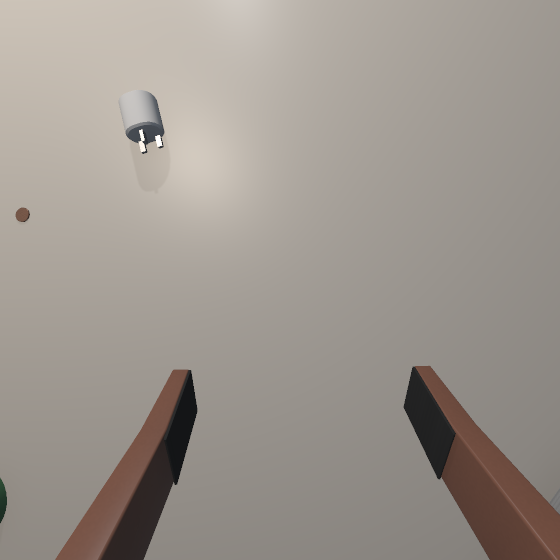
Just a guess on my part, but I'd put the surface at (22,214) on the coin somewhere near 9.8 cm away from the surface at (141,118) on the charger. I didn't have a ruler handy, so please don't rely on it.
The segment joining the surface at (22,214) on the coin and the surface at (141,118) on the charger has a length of 21 cm.
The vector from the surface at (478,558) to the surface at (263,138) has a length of 51.9 cm.
